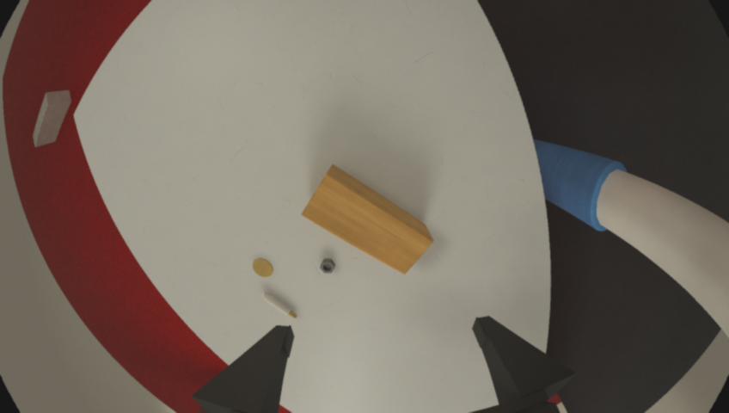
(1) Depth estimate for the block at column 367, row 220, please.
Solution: 18.6 cm
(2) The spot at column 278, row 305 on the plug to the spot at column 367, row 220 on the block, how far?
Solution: 15.3 cm
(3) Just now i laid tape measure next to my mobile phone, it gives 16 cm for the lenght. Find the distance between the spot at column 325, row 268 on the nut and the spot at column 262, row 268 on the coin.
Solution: 6.8 cm
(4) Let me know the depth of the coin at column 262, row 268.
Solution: 24.1 cm
